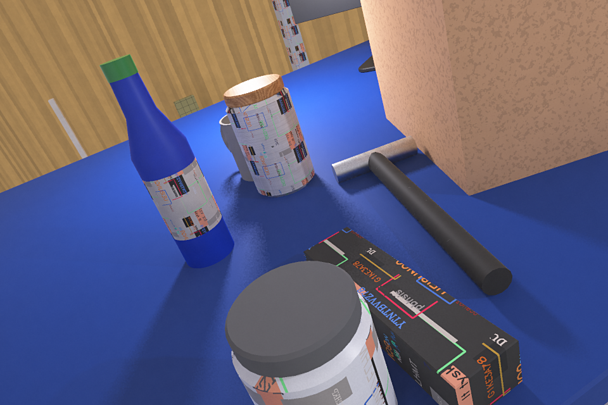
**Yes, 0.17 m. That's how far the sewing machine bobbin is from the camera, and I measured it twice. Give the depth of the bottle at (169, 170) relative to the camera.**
Somewhere near 0.434 m.

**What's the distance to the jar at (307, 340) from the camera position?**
0.206 m.

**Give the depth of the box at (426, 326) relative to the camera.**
Depth: 0.277 m.

